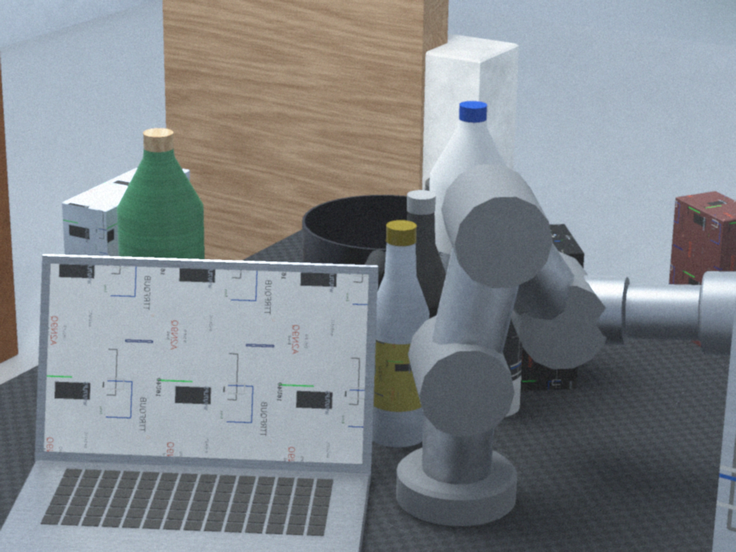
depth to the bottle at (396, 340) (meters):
1.82
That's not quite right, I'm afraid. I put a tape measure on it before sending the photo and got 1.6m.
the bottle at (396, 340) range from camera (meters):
1.6
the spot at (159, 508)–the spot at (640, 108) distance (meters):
3.7
